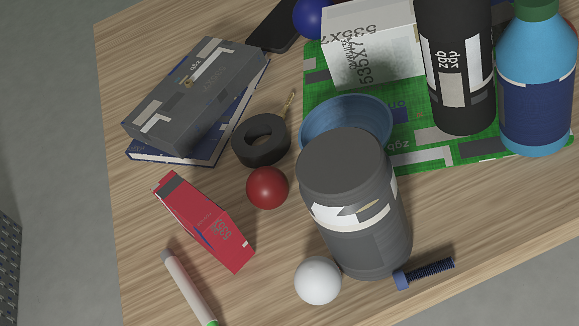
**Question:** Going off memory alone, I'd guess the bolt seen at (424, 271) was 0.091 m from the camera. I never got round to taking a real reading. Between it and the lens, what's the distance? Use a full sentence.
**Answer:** The z-distance from the camera to the bolt seen at (424, 271) is 0.431 m.

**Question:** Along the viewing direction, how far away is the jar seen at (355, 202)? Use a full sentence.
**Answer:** The distance from the camera to the jar seen at (355, 202) is 0.37 m.

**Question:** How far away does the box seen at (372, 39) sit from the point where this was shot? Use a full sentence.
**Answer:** The distance between the lens and the box seen at (372, 39) is 0.553 m.

